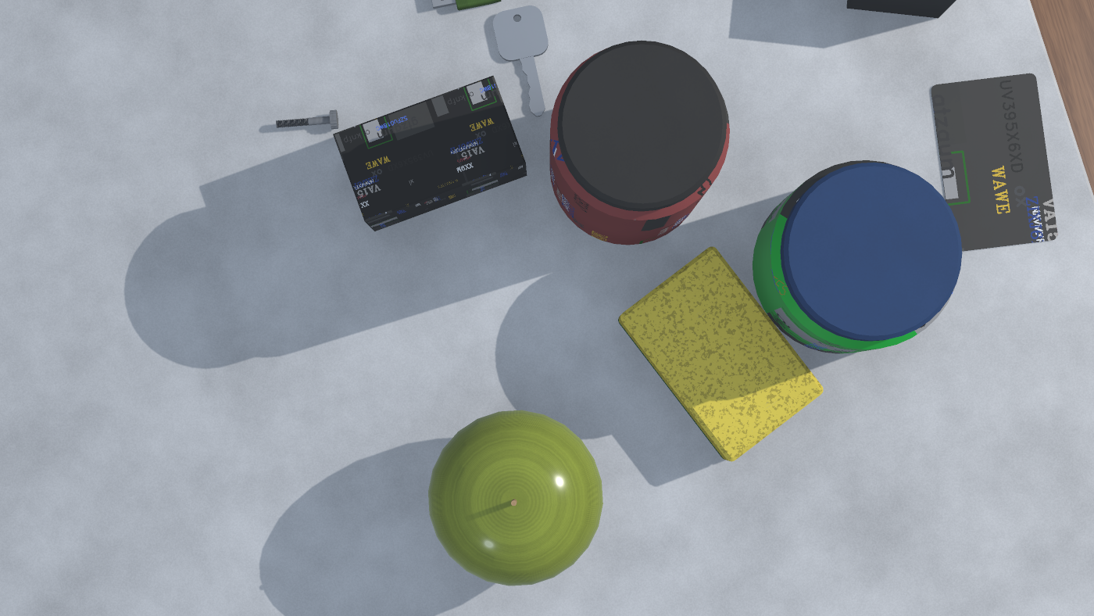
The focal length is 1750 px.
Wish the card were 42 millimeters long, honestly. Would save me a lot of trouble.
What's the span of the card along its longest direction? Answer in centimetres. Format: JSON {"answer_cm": 8.6}
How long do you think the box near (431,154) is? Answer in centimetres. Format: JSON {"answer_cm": 8.2}
